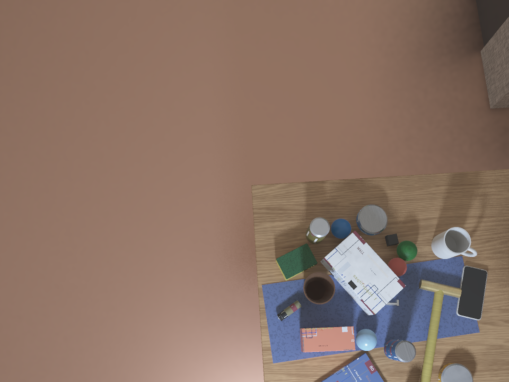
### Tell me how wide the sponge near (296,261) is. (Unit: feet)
0.2 ft.

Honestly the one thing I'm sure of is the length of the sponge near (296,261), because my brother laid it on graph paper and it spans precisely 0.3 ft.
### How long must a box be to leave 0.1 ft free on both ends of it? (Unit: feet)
0.5 ft.

